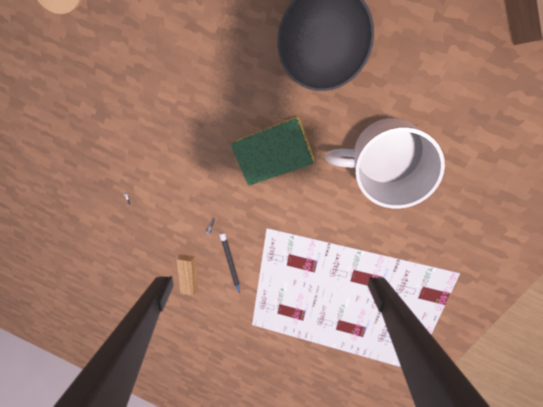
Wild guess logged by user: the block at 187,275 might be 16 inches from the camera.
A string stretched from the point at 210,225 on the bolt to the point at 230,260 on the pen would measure 2.8 inches.
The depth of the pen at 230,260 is 20.7 inches.
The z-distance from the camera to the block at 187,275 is 21.6 inches.
